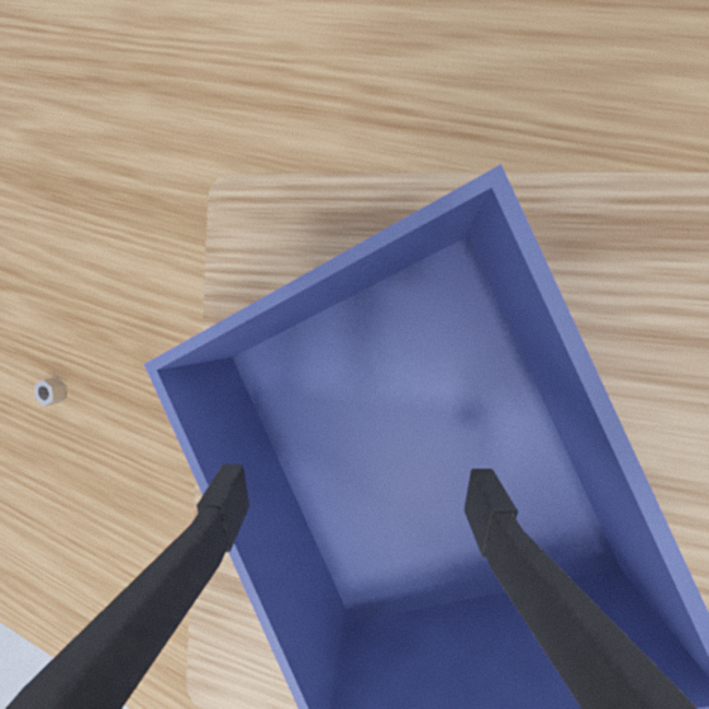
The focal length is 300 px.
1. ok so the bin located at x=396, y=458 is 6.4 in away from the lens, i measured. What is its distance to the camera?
6.4 in
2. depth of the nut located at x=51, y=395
approx. 8.3 in
